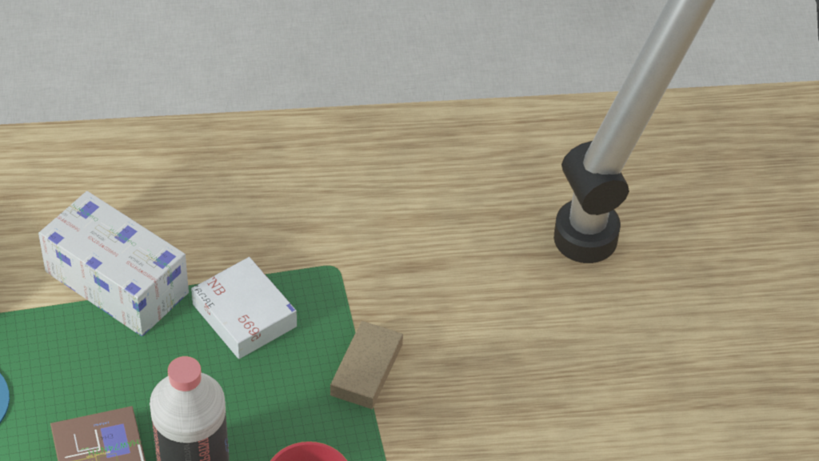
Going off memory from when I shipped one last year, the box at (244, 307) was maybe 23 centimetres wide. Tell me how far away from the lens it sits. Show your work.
Real span ≈ 7.8 cm
Edge pixels: (215, 331), (272, 283)
Span in the image = √((272 - 215)² + (331 - 283)²) = 75 px
Focal length ≈ 2010 px
Depth = focal length × real span / span in the image = 2010 × 7.8 / 75 = 209.0 cm
